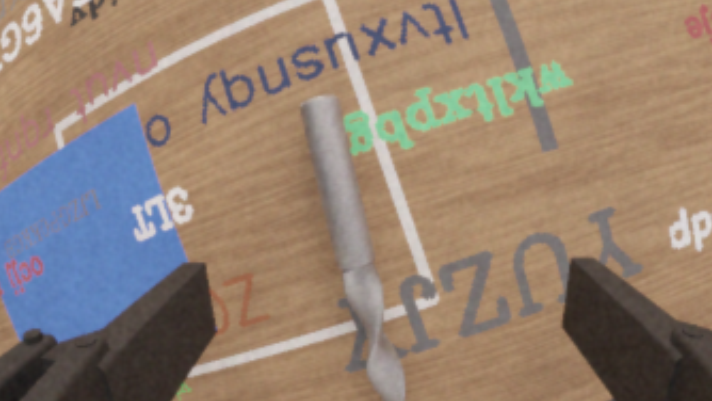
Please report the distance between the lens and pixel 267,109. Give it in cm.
13.7
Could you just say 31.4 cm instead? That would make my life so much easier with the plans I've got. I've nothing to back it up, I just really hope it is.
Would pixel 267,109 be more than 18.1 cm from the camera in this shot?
No
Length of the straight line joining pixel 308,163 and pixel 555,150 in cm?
7.6
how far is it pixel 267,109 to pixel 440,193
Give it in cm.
5.9
